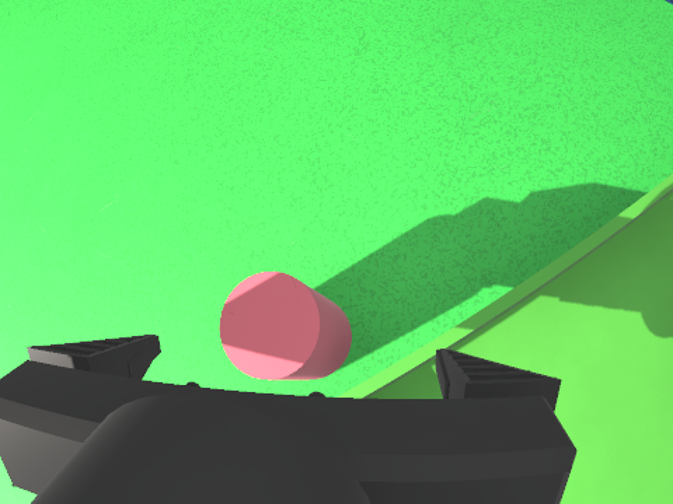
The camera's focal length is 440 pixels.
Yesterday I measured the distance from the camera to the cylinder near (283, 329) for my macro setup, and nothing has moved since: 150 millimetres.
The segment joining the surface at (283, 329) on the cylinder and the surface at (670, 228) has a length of 178 millimetres.
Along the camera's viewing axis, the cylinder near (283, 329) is 150 millimetres out.
